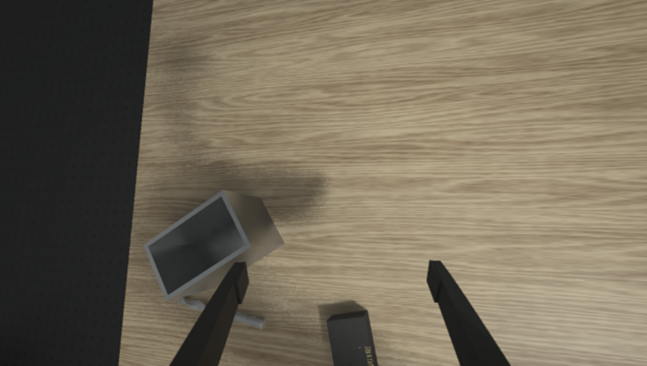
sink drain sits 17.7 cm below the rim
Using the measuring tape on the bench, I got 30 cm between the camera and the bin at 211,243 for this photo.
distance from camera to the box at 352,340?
That's 23.5 cm.
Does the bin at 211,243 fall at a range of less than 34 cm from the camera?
yes
